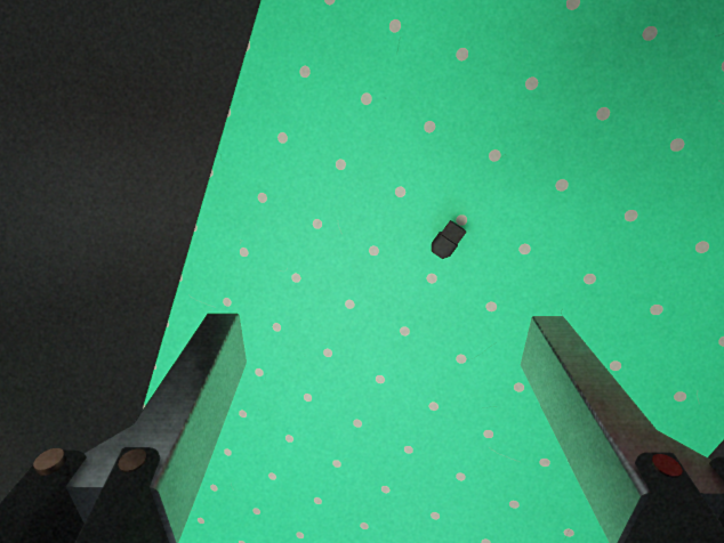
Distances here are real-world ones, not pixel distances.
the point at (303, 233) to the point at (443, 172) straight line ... 0.14 m.
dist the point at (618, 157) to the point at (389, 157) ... 0.18 m.
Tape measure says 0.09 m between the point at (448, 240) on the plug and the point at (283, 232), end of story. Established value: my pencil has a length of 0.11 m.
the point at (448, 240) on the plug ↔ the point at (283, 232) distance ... 0.09 m.
